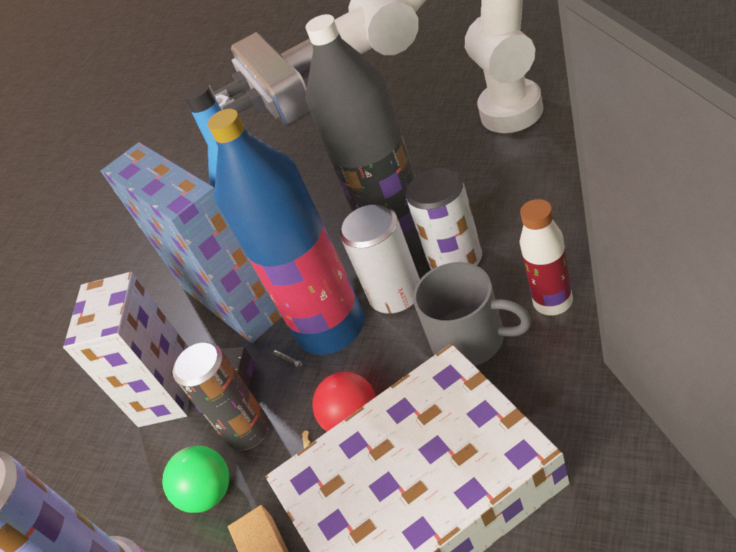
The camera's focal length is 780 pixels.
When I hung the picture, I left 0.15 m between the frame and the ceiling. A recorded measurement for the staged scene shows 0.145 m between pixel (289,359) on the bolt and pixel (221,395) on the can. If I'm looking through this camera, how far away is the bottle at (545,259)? 0.792 m
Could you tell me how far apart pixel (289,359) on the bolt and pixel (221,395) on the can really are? 0.145 m
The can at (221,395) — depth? 0.783 m
